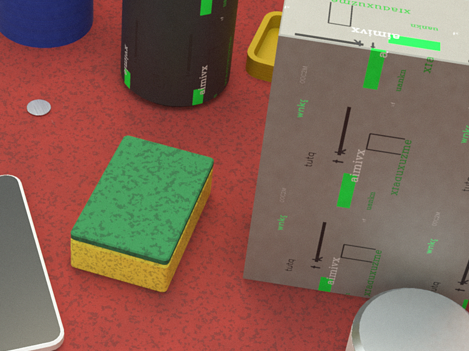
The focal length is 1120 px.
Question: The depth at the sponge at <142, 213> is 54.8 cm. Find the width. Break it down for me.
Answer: Distance ≈ 54.8 cm (from the question)
Endpoints: (93, 190), (191, 234)
Size in the image = √((191 − 93)² + (234 − 190)²) = 107 px
Real size = distance × size in the image ÷ focal length = 54.8 × 107 ÷ 1120 = 5.2 cm
